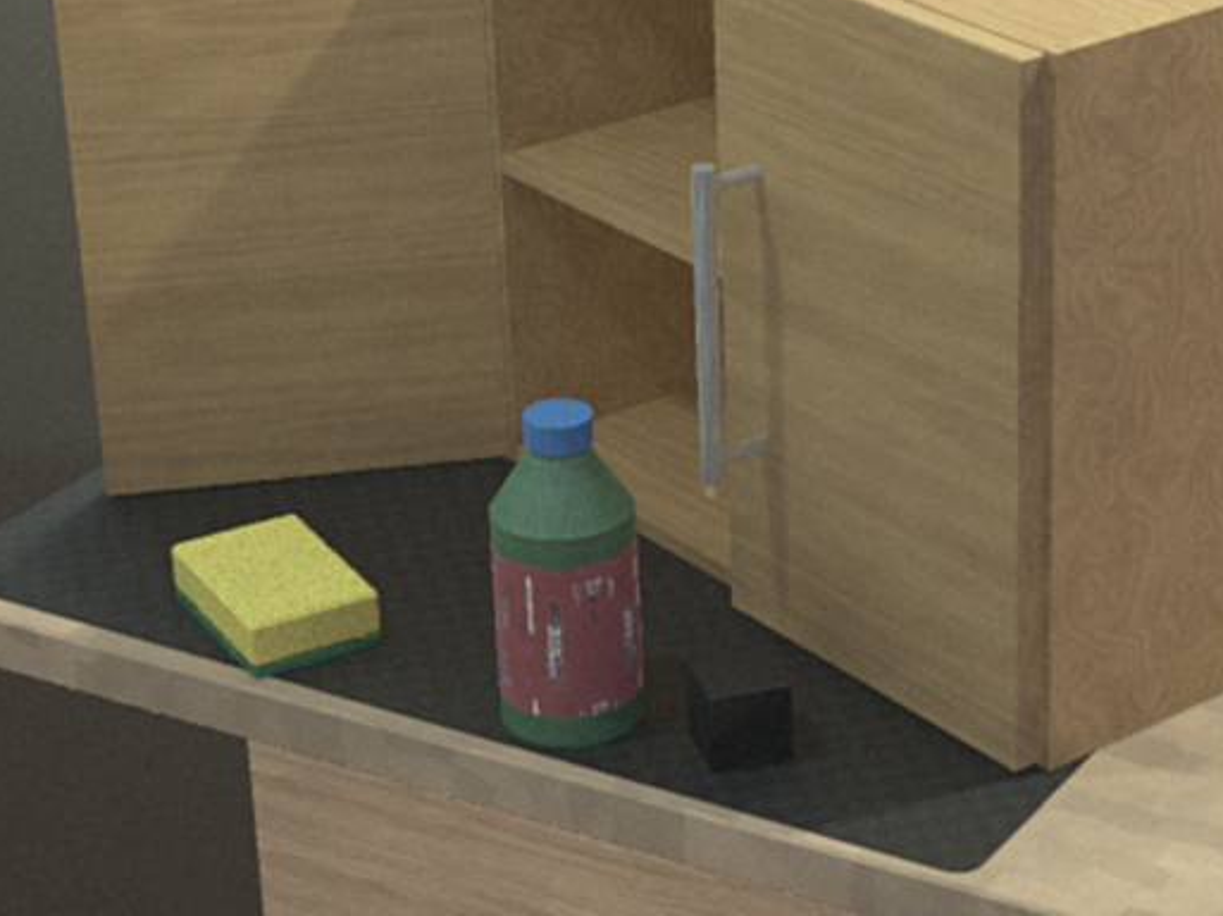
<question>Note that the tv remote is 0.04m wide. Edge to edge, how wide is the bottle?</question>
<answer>about 0.06m</answer>
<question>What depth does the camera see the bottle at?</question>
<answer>about 1.56m</answer>
